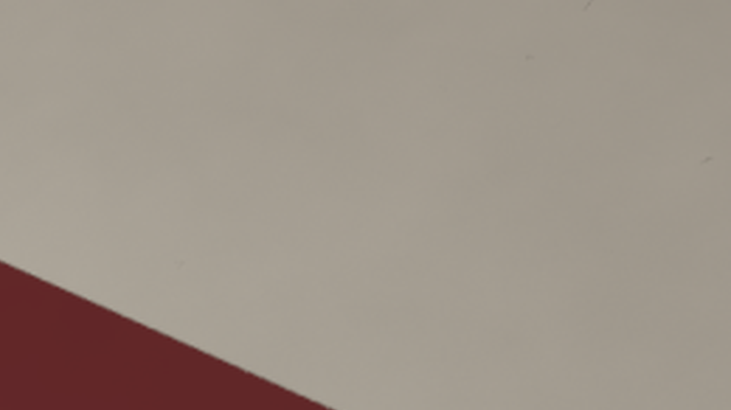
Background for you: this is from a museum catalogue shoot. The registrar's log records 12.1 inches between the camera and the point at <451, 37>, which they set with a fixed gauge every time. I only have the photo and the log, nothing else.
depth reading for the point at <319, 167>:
11.3 inches
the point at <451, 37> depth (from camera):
12.1 inches
